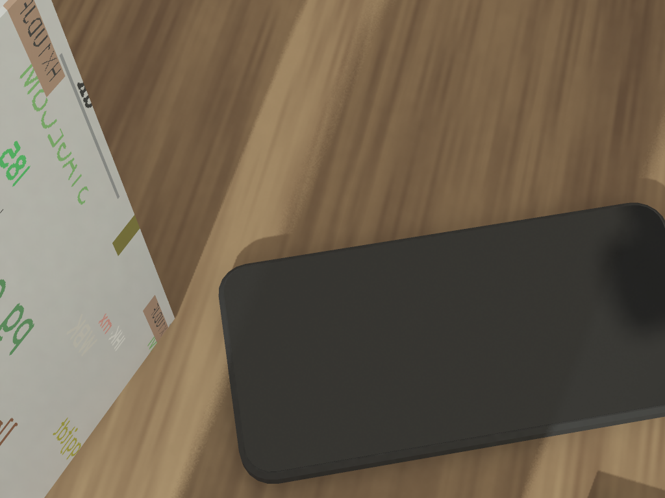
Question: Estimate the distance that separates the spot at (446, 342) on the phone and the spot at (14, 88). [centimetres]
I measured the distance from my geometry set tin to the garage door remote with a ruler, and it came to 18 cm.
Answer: 16.9

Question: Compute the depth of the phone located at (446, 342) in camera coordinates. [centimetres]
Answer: 32.4

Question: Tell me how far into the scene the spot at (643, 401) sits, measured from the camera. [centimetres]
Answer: 31.3

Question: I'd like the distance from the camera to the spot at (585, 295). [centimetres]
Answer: 33

